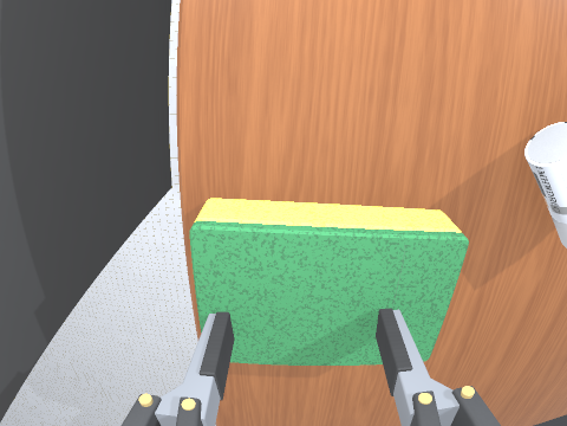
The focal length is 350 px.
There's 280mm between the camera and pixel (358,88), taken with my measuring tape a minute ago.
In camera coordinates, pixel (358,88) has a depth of 280mm.
